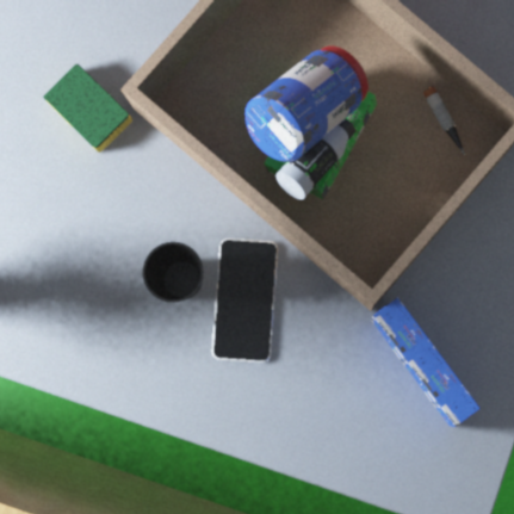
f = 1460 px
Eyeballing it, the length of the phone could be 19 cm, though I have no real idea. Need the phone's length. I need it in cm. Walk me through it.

Distance from the camera ≈ 185.2 cm
Opposite edges: (240, 361), (249, 239)
Size in pixels = √((249 - 240)² + (361 - 239)²) = 122 px
Physical size = distance from the camera · size in pixels / focal length = 185.2 · 122 / 1460 = 15.5 cm
